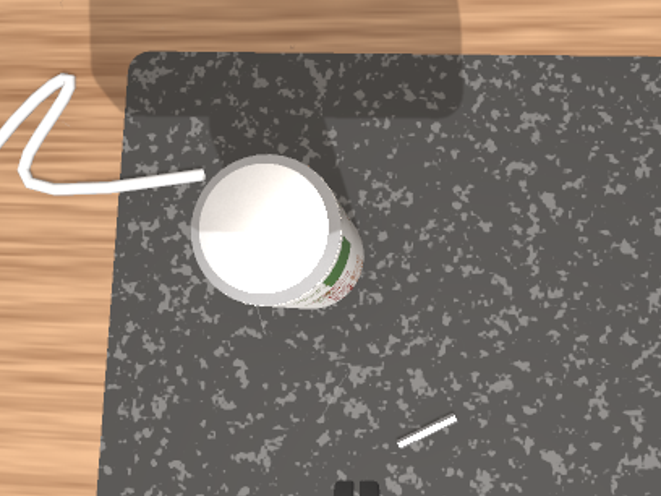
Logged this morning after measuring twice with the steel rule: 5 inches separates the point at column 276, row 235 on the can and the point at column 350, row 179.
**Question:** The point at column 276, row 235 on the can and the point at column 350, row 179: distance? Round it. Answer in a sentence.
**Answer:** The distance from the point at column 276, row 235 on the can to the point at column 350, row 179 is 5 inches.

